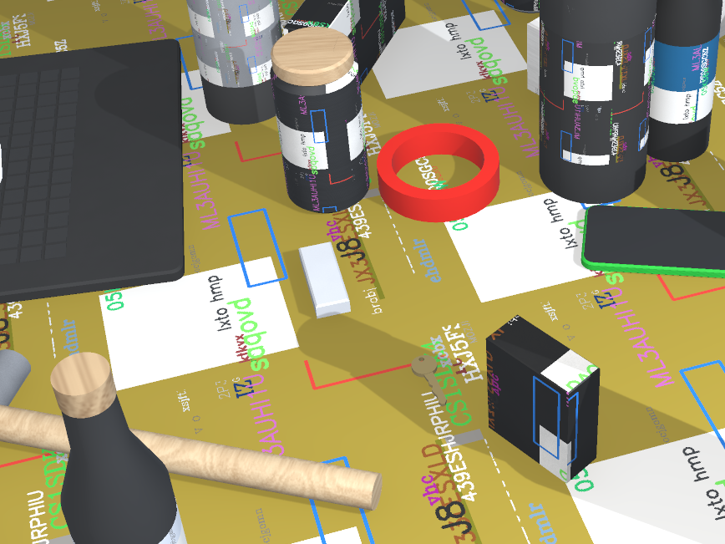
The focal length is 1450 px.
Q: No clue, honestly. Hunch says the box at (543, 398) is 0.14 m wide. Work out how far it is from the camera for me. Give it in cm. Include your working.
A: Real span ≈ 8.9 cm
Opposite edges: (486, 356), (596, 435)
Span in the image = √((596 − 486)² + (435 − 356)²) = 135 px
Depth = focal length × real span ÷ span in the image = 1450 × 8.9 ÷ 135 = 95.6 cm
